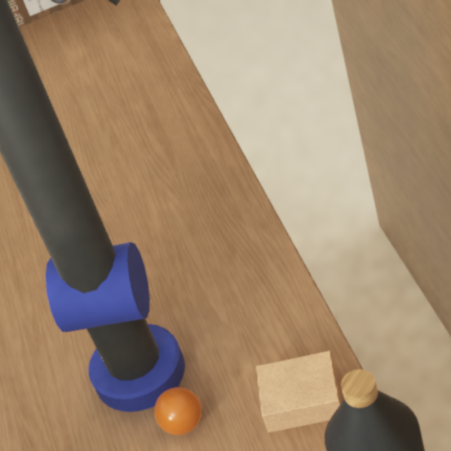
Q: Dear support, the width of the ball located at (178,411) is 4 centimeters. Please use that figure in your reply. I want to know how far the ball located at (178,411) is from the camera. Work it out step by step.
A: Actual size ~ 4.0 cm (from the question)
Edges: (154, 411), (201, 411)
Size in the image = 201 - 154 = 47 px
Focal length ~ 1210 px
Depth = focal length * actual size / size in the image = 1210 * 4.0 / 47 = 103.0 cm
